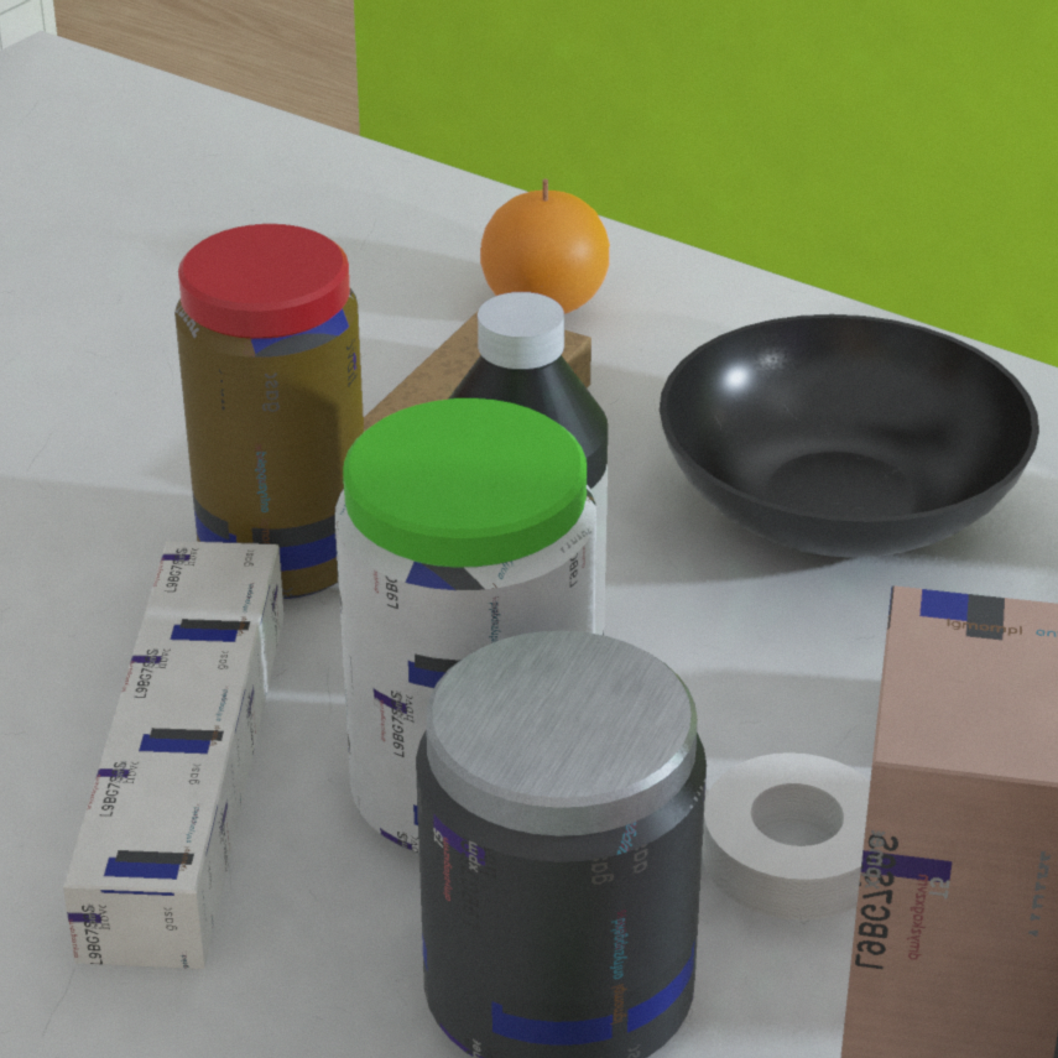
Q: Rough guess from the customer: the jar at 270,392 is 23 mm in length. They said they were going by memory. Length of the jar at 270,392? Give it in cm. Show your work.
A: Distance ≈ 95.8 cm
Opposite edges: (262, 224), (278, 550)
Span in the image = √((278 − 262)² + (550 − 224)²) = 326 px
Focal length ≈ 2500 px
Physical span = distance × span in the image / focal length = 95.8 × 326 / 2500 = 12.5 cm
